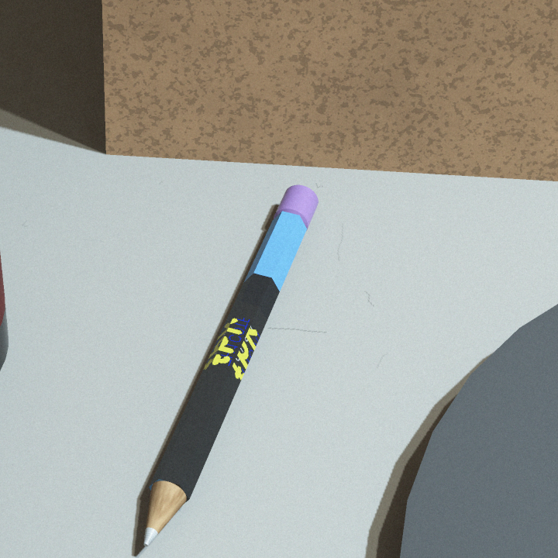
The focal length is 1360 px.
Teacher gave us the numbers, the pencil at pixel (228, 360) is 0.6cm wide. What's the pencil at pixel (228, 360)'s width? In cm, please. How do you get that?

Actual size = 0.6 cm (your figure)
No estimate is needed, so the answer is 0.6 cm.
